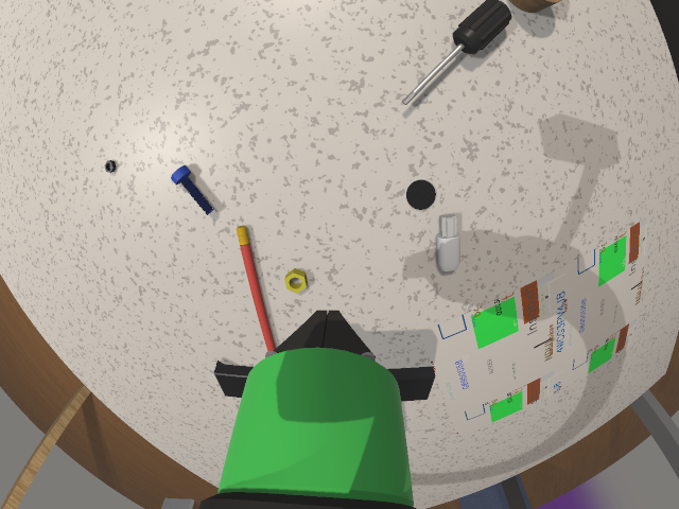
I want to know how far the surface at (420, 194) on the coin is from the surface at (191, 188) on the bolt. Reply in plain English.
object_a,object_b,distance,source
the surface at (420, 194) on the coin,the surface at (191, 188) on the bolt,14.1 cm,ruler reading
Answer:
Straight line: 14.1 cm.
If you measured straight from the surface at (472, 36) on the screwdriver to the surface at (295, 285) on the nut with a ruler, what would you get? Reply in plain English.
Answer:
I get 18.9 cm.
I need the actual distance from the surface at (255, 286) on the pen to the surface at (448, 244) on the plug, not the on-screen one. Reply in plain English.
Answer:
It comes to 12.8 cm.
